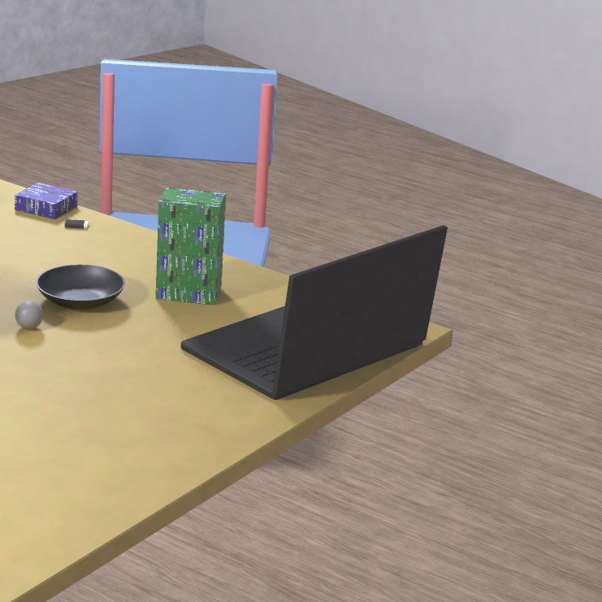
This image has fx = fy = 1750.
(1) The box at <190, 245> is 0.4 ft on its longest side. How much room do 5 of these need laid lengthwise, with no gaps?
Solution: 2 ft
